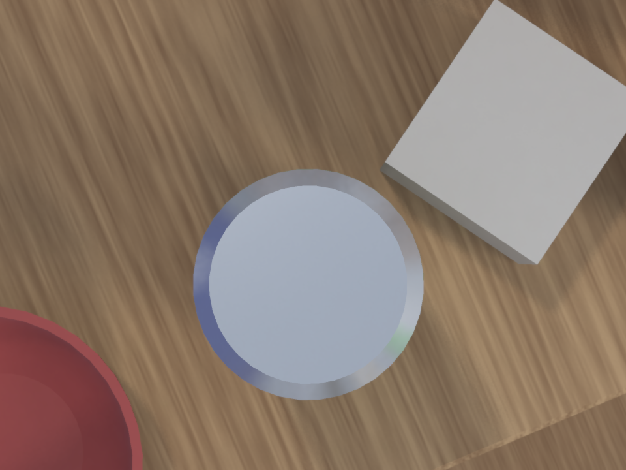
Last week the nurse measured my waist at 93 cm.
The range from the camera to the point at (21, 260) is 46.6 cm.
